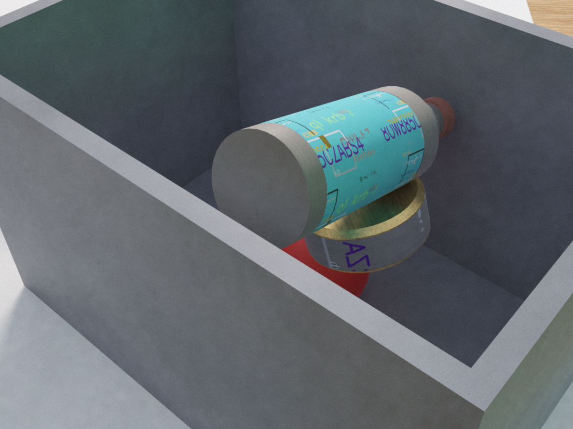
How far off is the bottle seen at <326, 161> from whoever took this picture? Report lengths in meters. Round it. 0.35
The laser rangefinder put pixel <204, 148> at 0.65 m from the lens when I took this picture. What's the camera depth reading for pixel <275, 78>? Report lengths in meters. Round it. 0.61
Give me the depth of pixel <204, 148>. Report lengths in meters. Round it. 0.65
